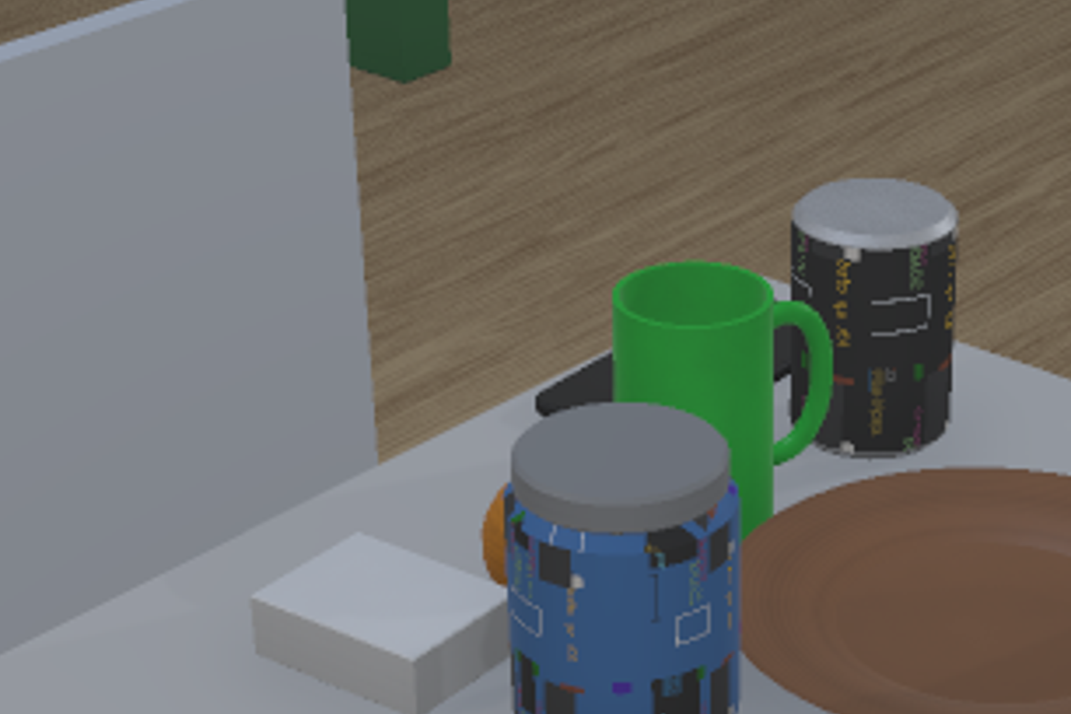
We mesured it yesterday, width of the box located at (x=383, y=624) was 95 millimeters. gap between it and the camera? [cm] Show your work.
Actual size ≈ 9.5 cm (as stated)
Endpoints: (274, 583), (496, 666)
Size in pixels = sqrt((496 - 274)^2 + (666 - 583)^2) = 237 px
Focal length ≈ 2870 px
Distance = focal length * actual size / size in pixels = 2870 * 9.5 / 237 = 115.0 cm
